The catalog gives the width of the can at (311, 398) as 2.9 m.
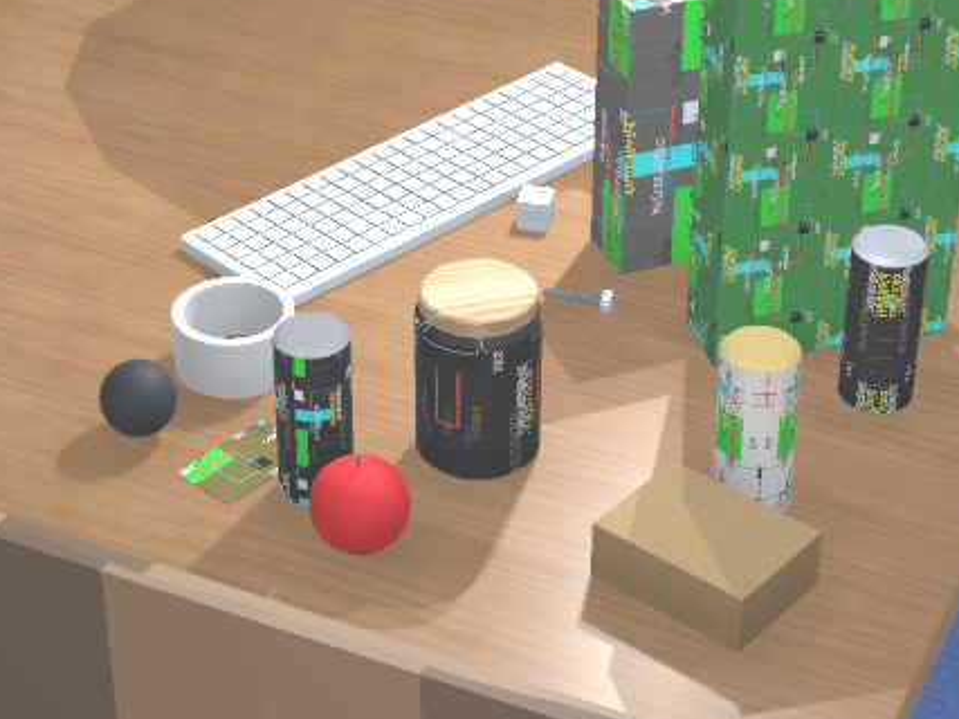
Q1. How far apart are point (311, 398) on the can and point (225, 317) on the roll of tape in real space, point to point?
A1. 0.24 m

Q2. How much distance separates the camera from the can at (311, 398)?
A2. 1.7 m

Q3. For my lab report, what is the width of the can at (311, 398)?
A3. It looks closer to 0.05 m, so I'd double-check that 2.9 m.

